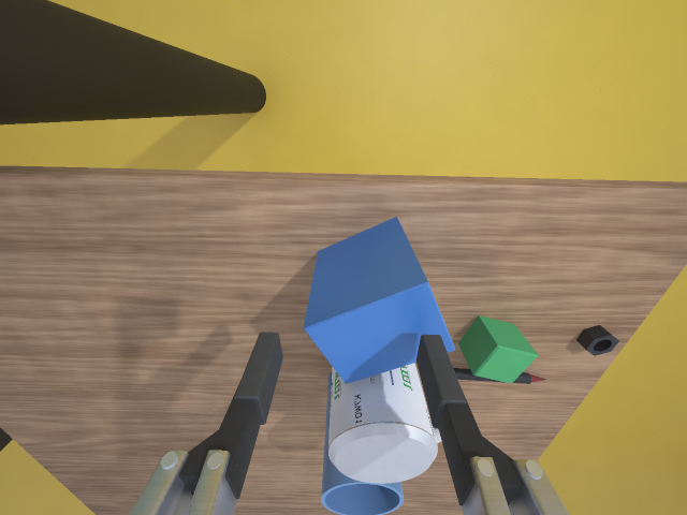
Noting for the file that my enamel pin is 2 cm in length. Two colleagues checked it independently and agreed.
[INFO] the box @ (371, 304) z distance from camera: 13.7 cm.
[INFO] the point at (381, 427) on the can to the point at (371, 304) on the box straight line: 6.9 cm.
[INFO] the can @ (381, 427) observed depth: 14.4 cm.
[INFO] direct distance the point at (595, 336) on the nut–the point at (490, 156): 67.2 cm.
